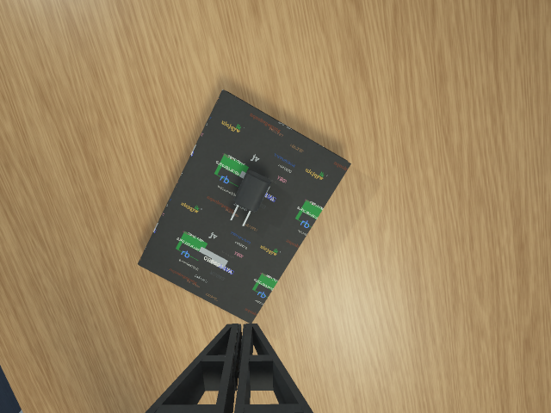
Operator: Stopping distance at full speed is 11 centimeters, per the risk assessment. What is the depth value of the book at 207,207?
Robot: 34 centimeters.
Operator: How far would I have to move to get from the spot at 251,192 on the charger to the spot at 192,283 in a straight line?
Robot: 12.3 centimeters.
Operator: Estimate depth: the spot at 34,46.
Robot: 33.1 centimeters.
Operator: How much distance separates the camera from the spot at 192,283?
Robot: 36.2 centimeters.
